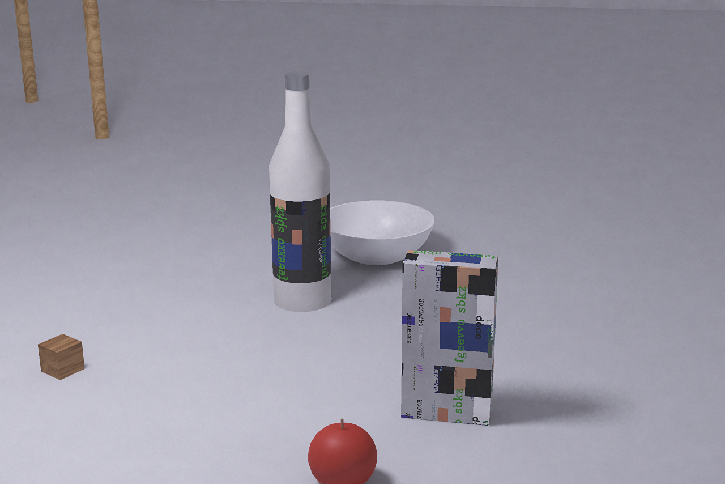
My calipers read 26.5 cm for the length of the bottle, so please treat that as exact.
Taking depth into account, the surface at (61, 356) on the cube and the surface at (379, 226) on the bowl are 49.2 cm apart.
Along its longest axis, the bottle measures 26.5 cm.
